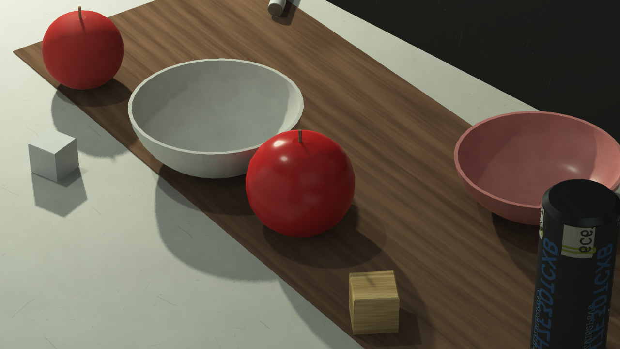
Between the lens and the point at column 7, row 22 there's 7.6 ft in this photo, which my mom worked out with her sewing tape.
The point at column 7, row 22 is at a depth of 7.6 ft.
